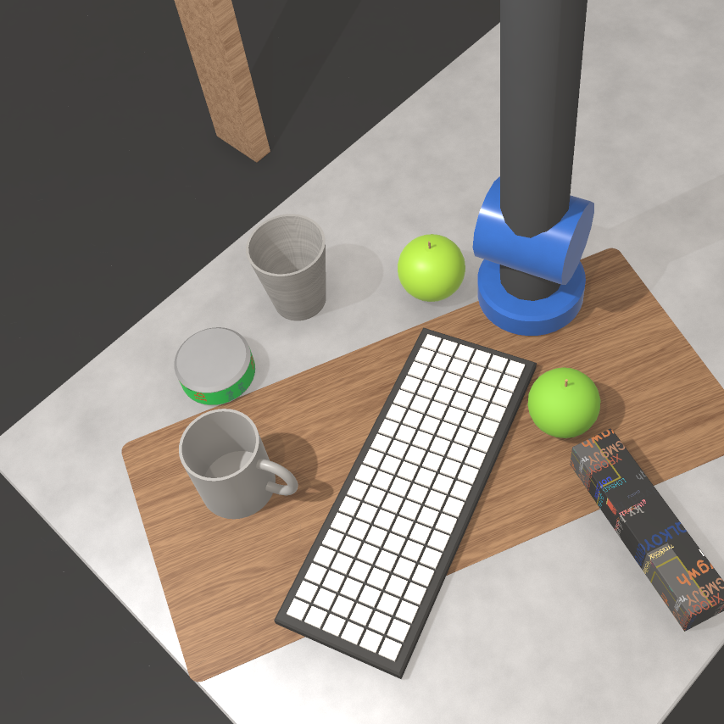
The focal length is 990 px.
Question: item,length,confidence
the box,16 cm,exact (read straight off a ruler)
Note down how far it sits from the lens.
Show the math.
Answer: Actual size ≈ 16.0 cm, as given
Opposite edges: (588, 439), (711, 616)
Size in pixels = √((711 − 588)² + (616 − 439)²) = 216 px
Distance from the camera = focal length × actual size / size in pixels = 990 × 16.0 / 216 = 73.3 cm
